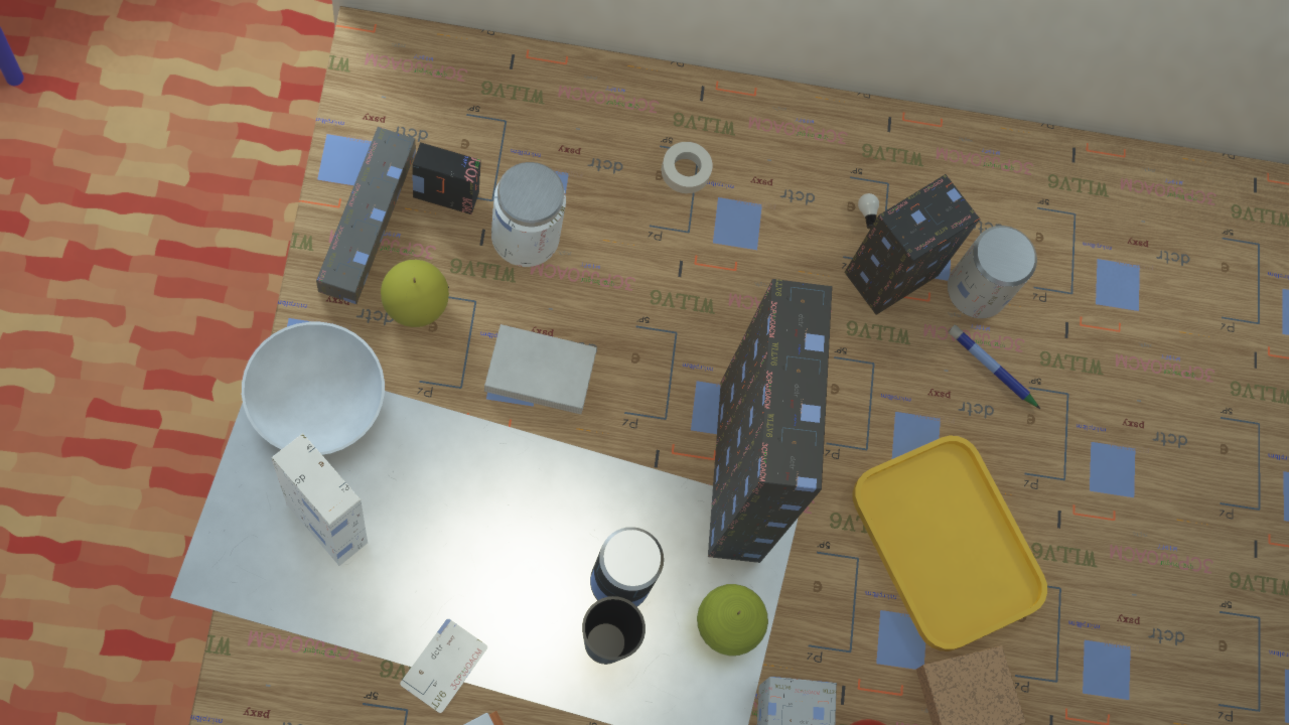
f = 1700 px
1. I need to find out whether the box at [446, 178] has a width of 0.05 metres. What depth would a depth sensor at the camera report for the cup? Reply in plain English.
Depth: 1.82 metres.
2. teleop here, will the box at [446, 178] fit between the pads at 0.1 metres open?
yep
